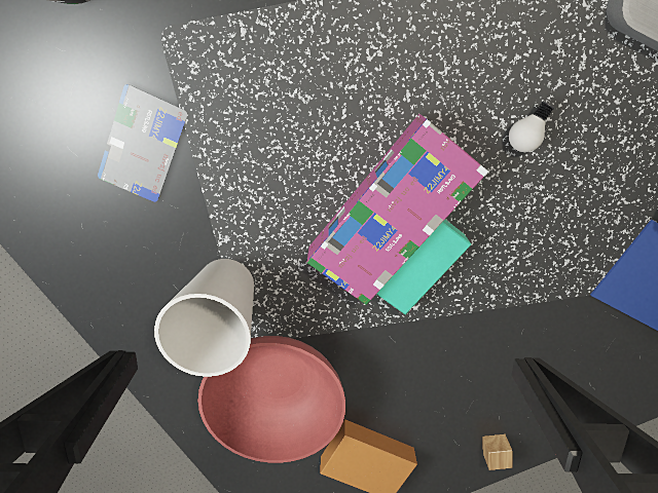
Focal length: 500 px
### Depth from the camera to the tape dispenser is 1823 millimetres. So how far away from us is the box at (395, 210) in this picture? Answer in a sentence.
The z-distance from the camera to the box at (395, 210) is 399 millimetres.

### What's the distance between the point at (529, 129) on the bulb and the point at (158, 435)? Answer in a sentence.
The vector from the point at (529, 129) on the bulb to the point at (158, 435) has a length of 1333 millimetres.

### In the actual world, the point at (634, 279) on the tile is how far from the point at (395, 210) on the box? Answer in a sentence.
Going straight from the point at (634, 279) on the tile to the point at (395, 210) on the box covers 245 millimetres.

